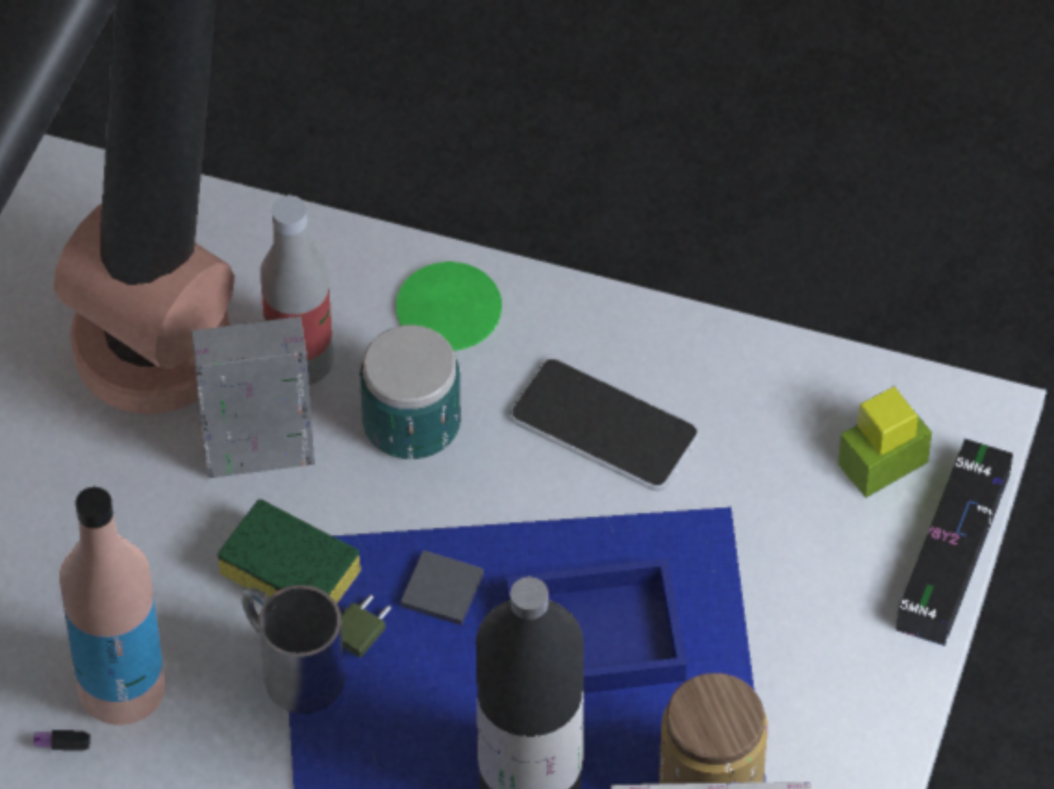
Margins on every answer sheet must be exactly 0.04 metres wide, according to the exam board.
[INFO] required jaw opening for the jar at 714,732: 0.09 metres
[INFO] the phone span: 0.16 metres
